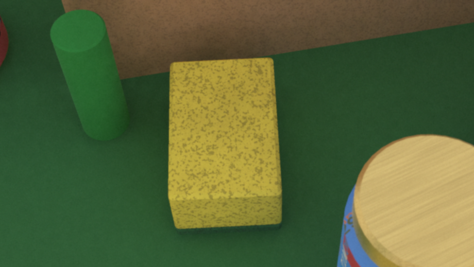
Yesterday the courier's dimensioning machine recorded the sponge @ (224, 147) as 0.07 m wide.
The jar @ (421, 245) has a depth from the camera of 0.385 m.
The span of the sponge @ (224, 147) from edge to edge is 0.07 m.
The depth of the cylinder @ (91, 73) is 0.536 m.
